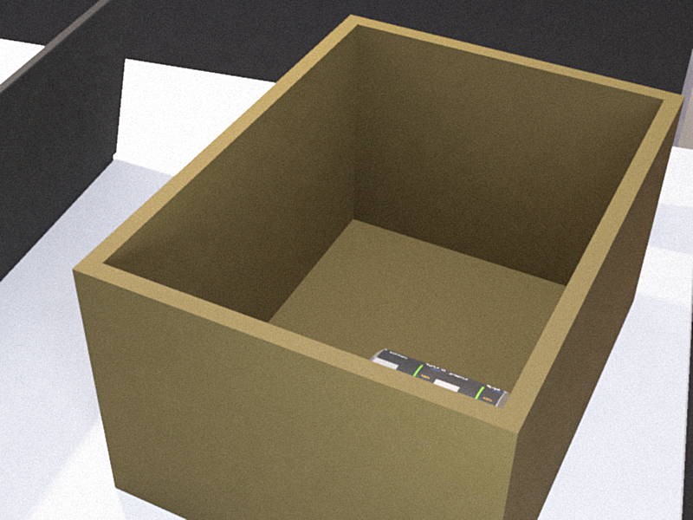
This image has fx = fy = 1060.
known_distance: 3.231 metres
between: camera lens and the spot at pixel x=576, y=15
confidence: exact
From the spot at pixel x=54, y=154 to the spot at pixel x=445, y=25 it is 2.205 metres.
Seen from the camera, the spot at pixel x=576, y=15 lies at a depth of 3.231 metres.
